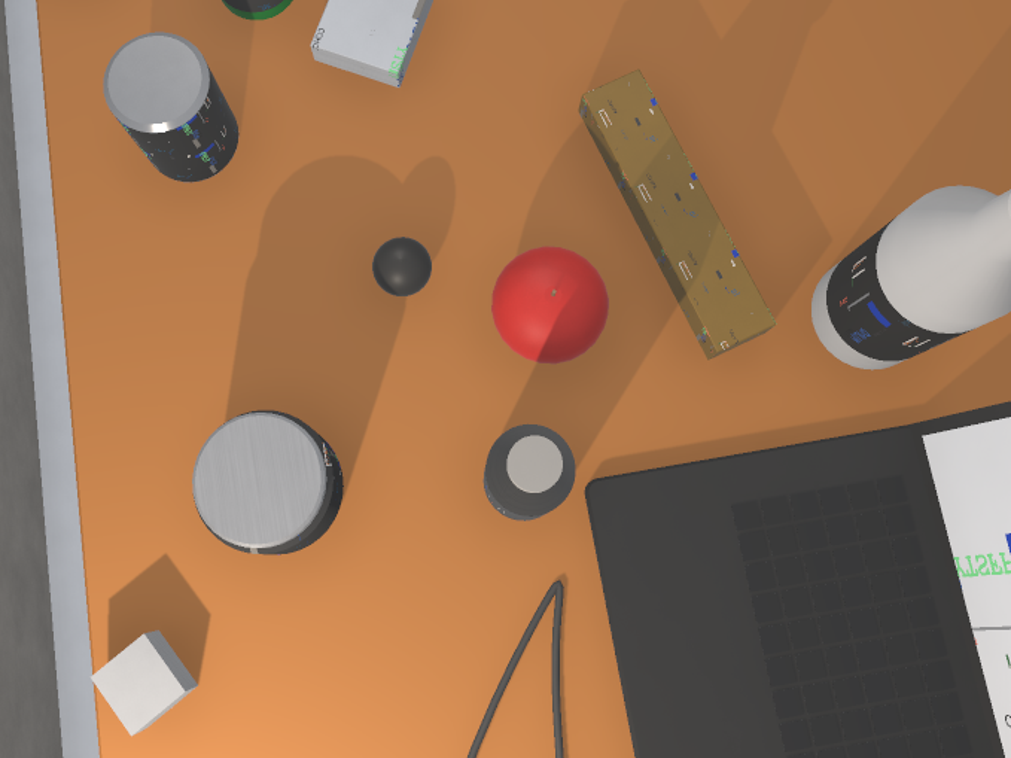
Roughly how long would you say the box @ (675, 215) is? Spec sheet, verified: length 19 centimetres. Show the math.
Actual size ≈ 19.0 cm (as stated)
No estimate is needed, so the answer is 19.0 cm.
